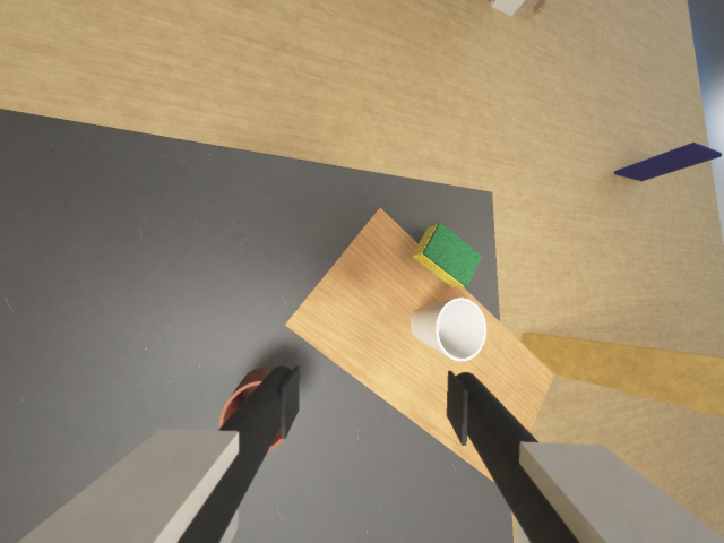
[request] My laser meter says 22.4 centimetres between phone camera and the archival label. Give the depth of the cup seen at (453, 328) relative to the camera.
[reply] 40.7 centimetres
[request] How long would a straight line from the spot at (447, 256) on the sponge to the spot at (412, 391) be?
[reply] 21.4 centimetres
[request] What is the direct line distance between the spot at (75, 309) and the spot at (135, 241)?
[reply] 8.9 centimetres
